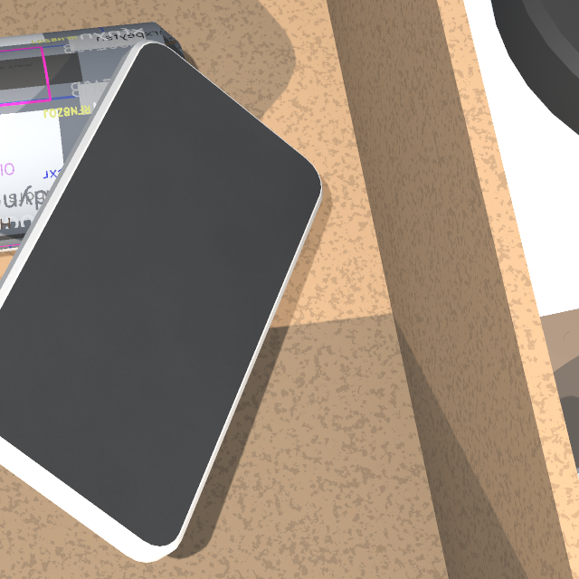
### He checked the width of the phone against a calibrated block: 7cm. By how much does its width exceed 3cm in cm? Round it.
4cm

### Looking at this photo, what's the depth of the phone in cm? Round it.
50cm

